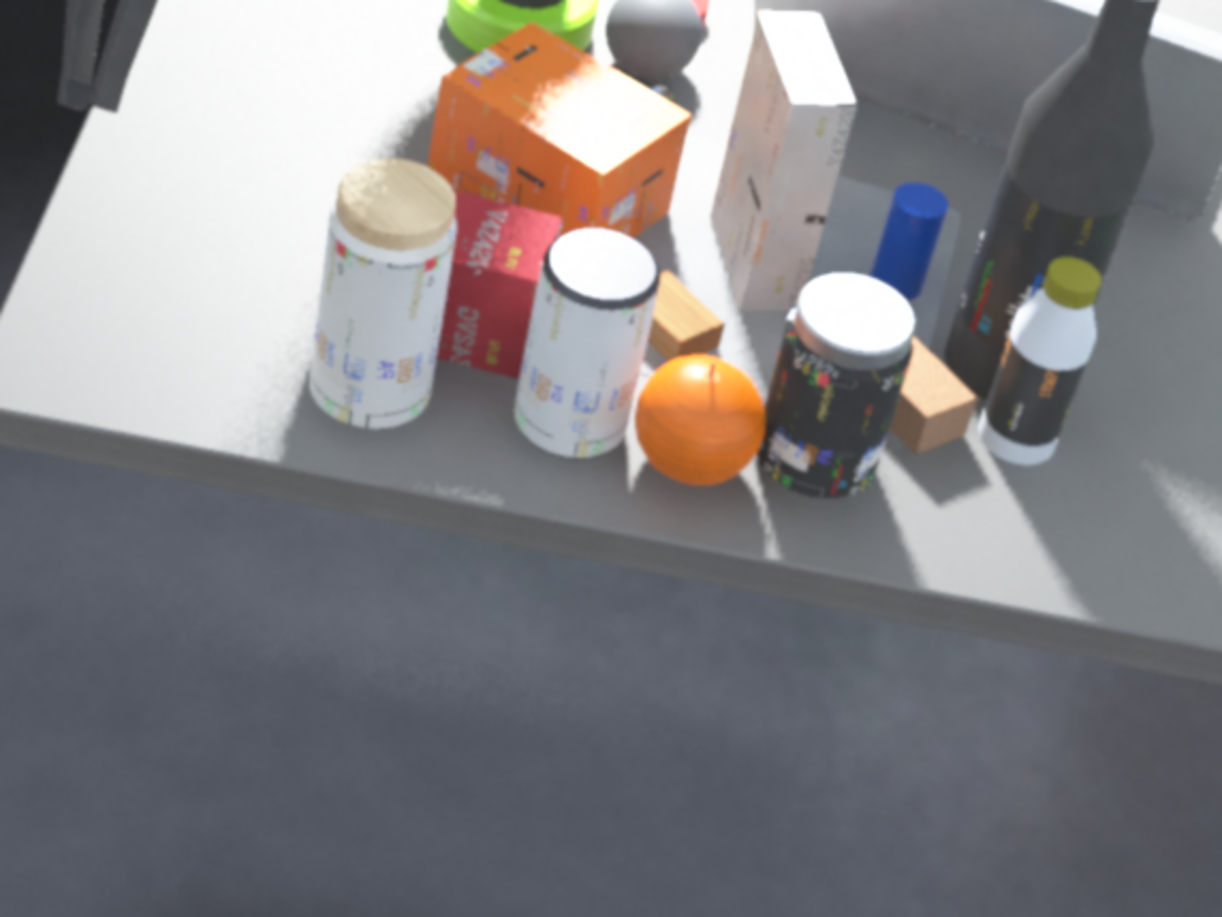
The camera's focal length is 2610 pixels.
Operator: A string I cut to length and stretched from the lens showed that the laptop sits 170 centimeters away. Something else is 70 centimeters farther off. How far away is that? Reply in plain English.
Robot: That comes to 240 centimeters.
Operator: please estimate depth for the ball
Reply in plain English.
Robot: The depth is 178 centimeters.
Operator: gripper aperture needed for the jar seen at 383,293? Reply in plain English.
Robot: 7 centimeters
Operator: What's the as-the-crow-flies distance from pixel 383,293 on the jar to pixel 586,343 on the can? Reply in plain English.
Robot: 12 centimeters
